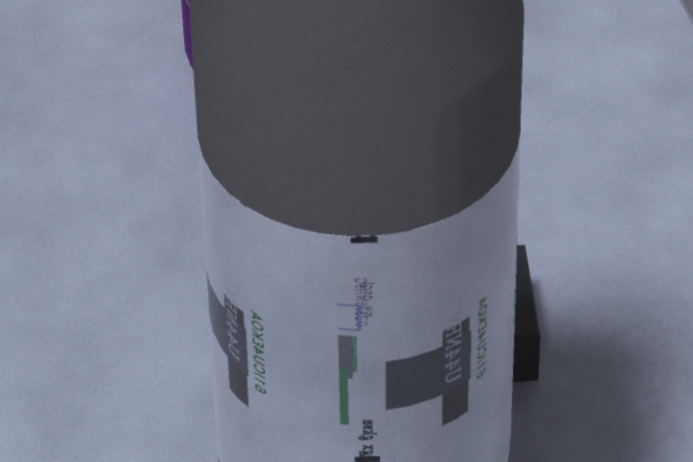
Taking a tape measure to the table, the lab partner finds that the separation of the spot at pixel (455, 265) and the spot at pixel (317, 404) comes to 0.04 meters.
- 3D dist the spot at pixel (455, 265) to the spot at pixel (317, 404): 0.04 meters
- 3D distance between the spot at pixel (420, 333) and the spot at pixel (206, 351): 0.13 meters
